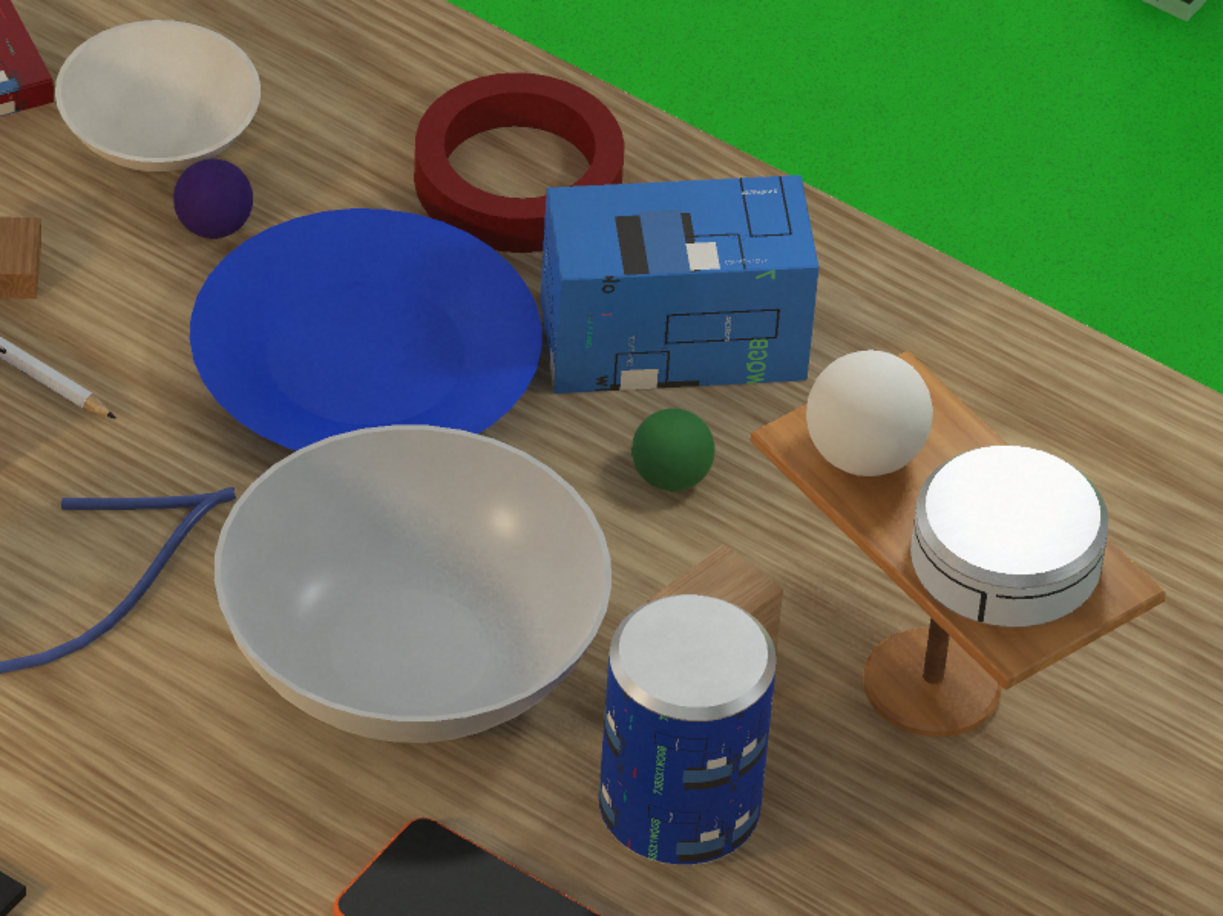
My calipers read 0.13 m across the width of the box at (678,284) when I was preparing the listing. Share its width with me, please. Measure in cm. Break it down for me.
Actual size = 13.0 cm, as given
So the width is 13.0 cm.
